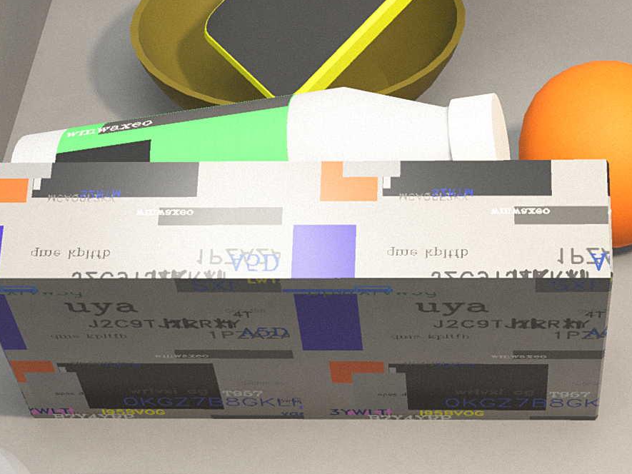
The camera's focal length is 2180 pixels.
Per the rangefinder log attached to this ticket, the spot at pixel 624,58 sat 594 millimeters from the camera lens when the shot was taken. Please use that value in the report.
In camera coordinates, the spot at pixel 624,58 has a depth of 594 millimeters.
